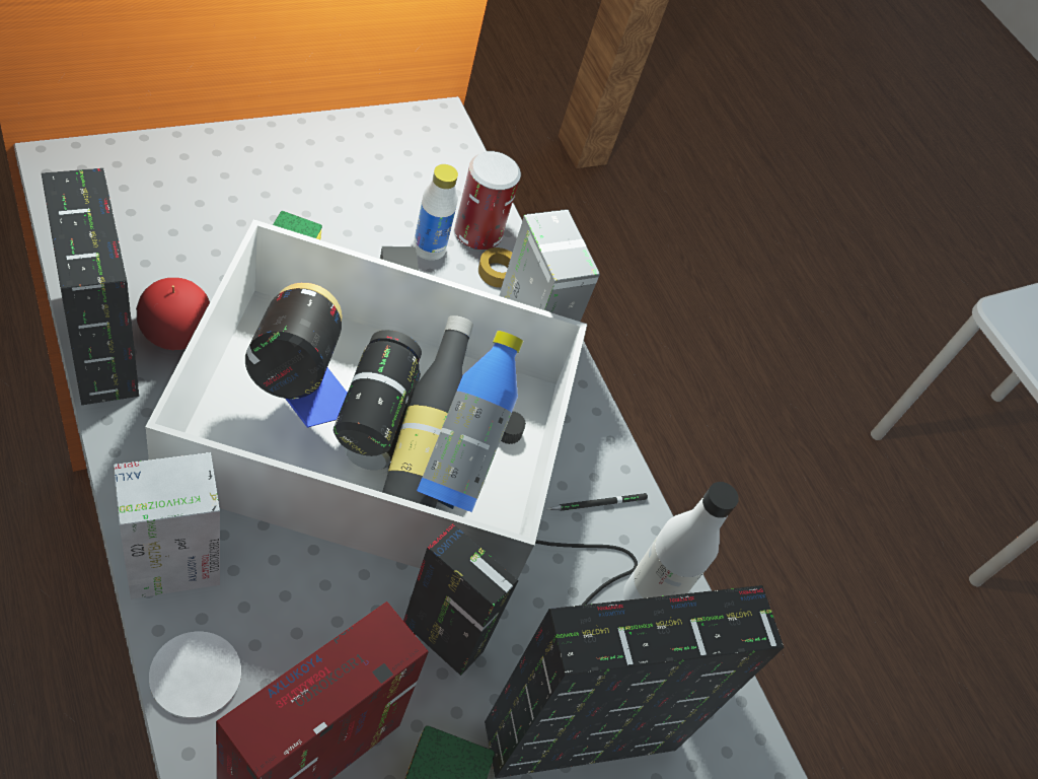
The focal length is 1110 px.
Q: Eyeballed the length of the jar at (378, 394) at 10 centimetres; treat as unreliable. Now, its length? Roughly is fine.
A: 14 centimetres
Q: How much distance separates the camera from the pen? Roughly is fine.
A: 129 centimetres
